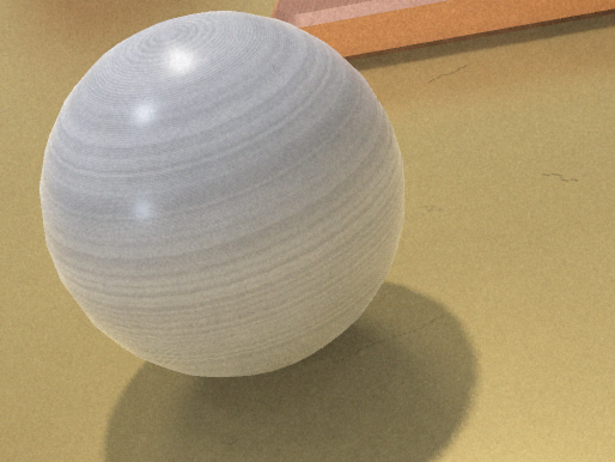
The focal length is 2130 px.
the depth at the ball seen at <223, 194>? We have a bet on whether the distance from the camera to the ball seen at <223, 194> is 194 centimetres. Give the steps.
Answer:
True size ≈ 5.5 cm
Edge pixels: (40, 193), (403, 193)
Size in the image = 403 - 40 = 363 px
Depth = focal length · true size / size in the image = 2130 · 5.5 / 363 = 32.3 cm
